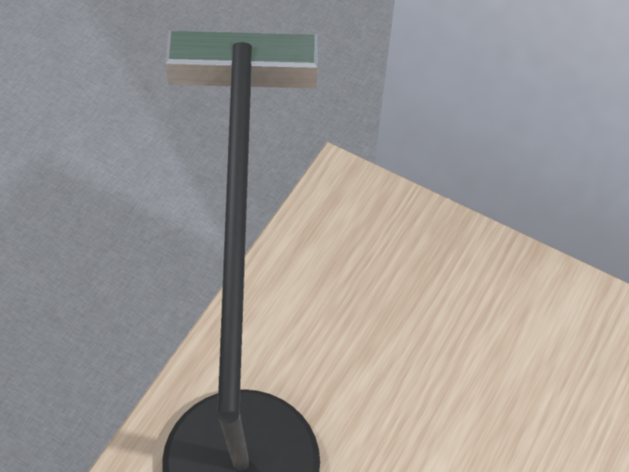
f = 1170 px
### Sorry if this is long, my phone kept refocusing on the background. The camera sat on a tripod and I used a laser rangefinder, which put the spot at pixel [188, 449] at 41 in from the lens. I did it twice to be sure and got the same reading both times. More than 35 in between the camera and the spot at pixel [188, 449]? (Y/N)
Y

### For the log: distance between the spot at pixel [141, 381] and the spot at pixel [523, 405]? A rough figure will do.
55 in

